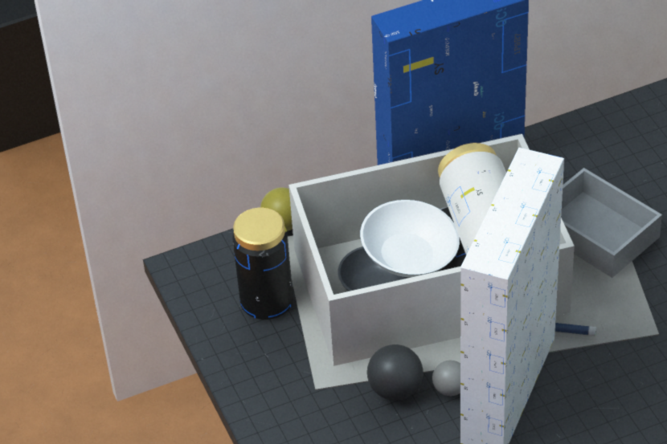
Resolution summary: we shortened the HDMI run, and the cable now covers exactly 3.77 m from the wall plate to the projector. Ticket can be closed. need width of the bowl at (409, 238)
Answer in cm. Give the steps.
Distance from the camera ~ 251.2 cm
Edges: (361, 238), (459, 238)
Apparent size = 459 - 361 = 98 px
Focal length ~ 2060 px
True size = distance from the camera * apparent size / focal length = 251.2 * 98 / 2060 = 12.0 cm
